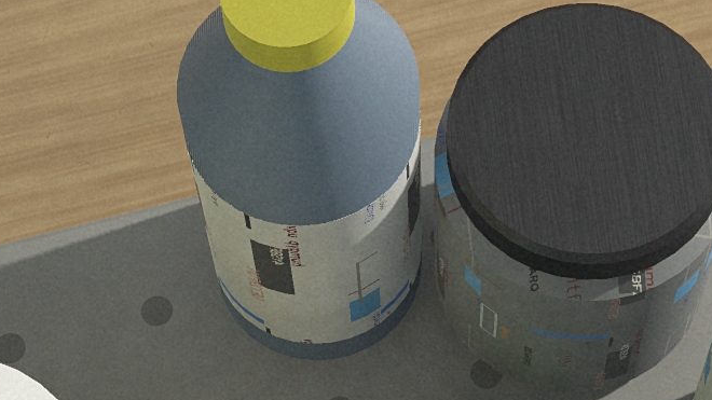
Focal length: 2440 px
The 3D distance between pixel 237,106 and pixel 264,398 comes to 5.7 inches.
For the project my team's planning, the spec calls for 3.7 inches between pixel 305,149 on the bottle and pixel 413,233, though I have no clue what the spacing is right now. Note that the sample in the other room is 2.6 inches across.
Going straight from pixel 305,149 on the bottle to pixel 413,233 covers 3.5 inches.
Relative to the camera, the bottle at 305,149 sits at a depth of 22.5 inches.
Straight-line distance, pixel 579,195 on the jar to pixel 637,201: 0.6 inches.
